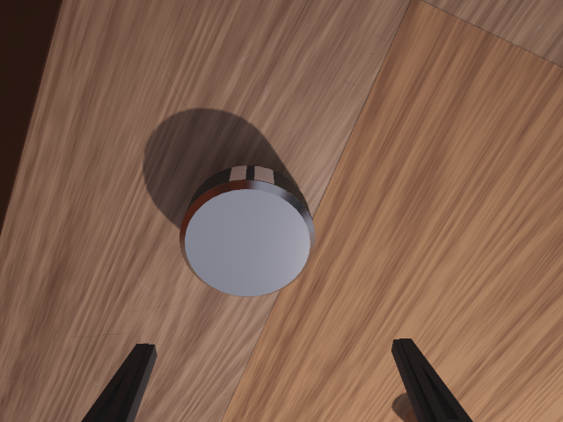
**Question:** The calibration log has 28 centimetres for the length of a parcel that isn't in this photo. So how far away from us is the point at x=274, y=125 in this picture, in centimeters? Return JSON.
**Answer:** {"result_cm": 22}

